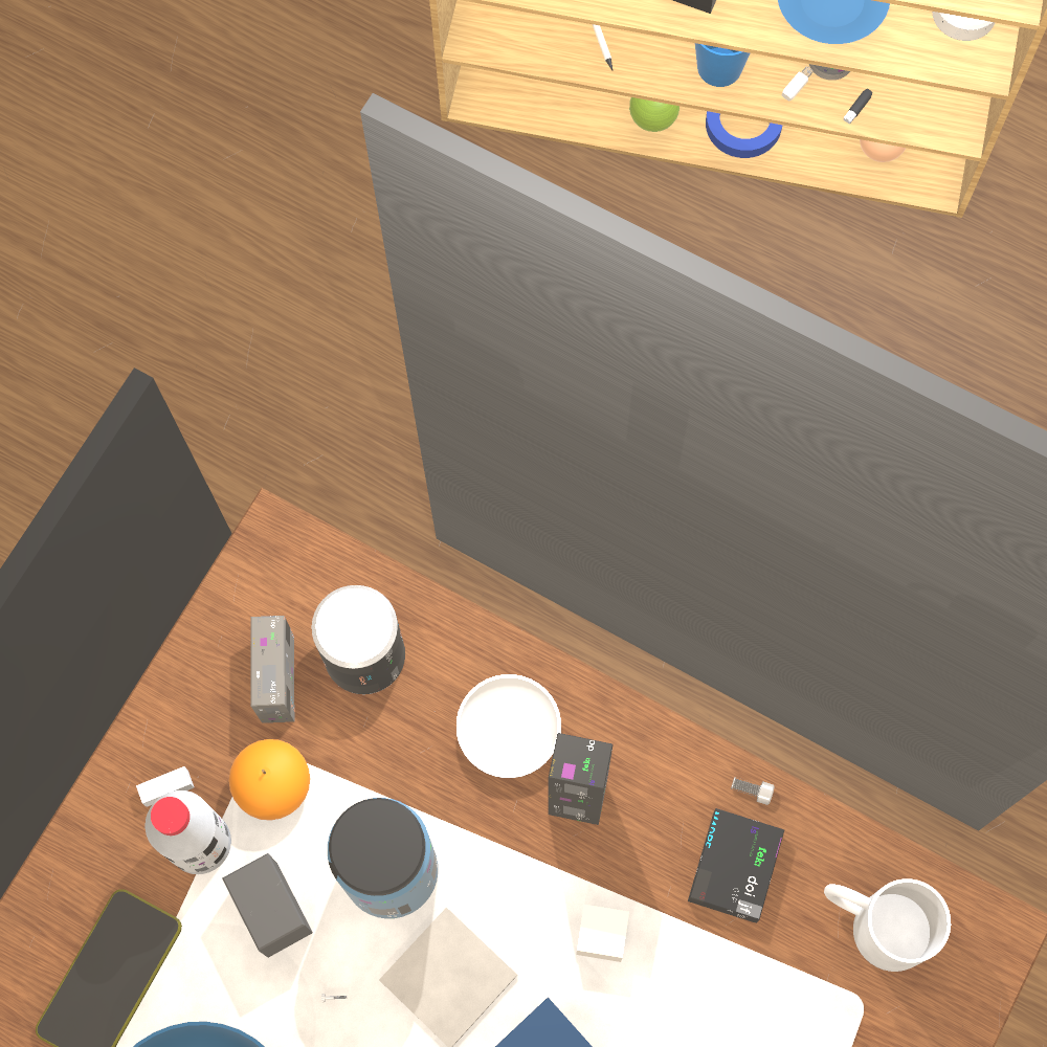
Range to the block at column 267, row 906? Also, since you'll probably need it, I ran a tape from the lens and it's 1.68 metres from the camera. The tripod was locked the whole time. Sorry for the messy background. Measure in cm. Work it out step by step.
Depth = 168.0 cm (your figure)
There's nothing to calculate: the depth is 168.0 cm.
